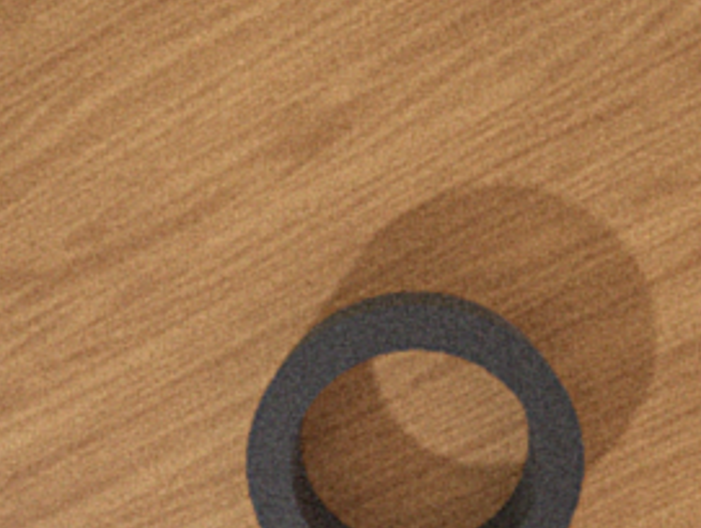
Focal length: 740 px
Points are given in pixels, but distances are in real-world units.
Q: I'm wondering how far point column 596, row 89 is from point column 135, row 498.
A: 19.8cm
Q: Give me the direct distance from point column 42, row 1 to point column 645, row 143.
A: 17.9cm
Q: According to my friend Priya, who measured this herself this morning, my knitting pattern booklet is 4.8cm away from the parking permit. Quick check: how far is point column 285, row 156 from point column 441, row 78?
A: 5.1cm
